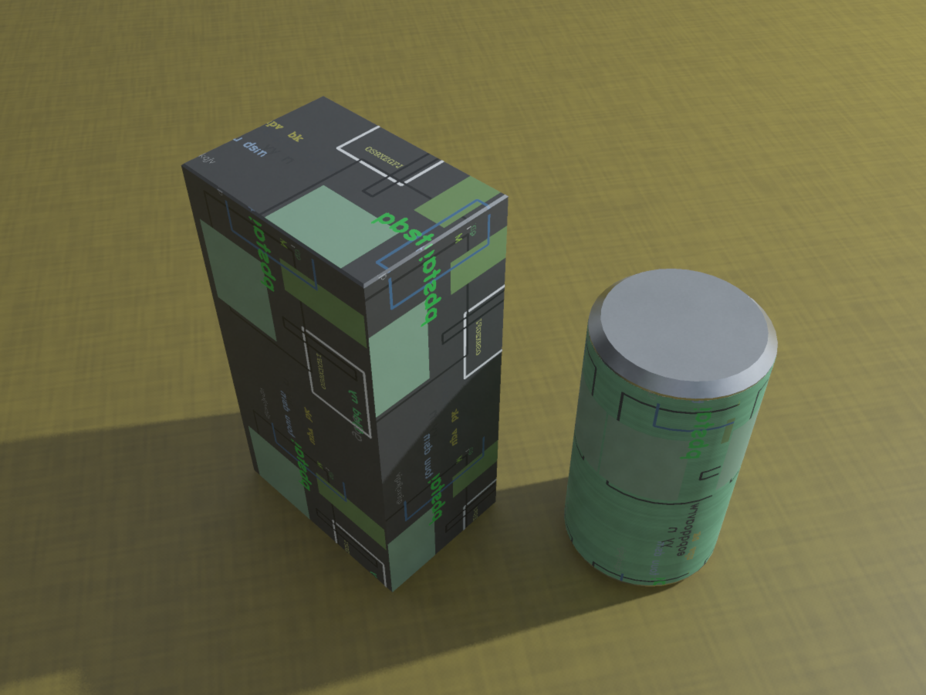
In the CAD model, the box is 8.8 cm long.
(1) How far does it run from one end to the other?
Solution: 8.8 cm
